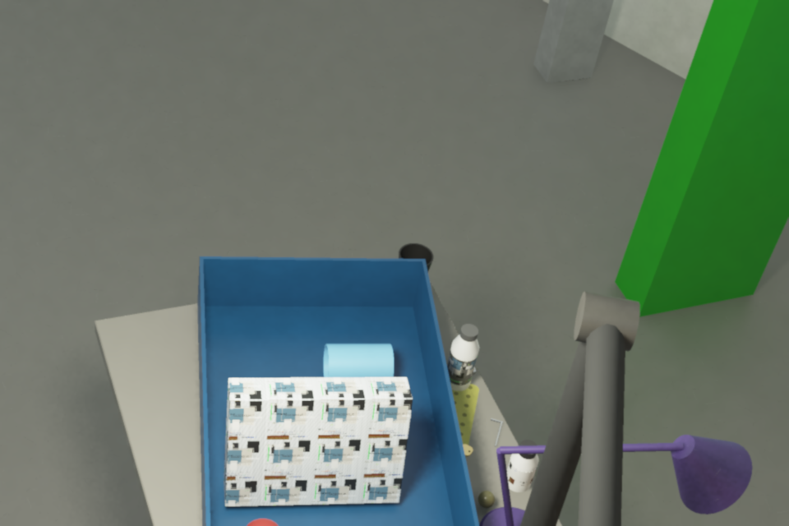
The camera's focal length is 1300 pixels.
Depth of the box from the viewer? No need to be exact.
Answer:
Around 197 centimetres.
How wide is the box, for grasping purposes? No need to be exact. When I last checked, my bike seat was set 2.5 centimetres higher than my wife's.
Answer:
28 centimetres wide.
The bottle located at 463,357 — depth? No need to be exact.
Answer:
Its depth is about 221 centimetres.
